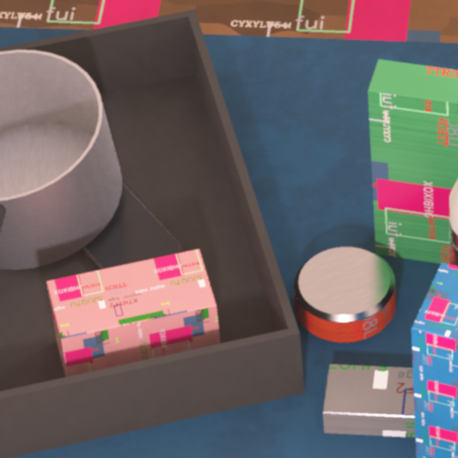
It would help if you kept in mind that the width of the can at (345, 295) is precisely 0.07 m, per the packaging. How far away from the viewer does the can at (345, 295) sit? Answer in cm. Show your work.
Physical size = 7.0 cm (from the question)
Opposite edges: (295, 294), (395, 294)
Size in pixels = 395 - 295 = 100 px
Focal length ≈ 3040 px
Distance = focal length · physical size / size in pixels = 3040 · 7.0 / 100 = 212.8 cm
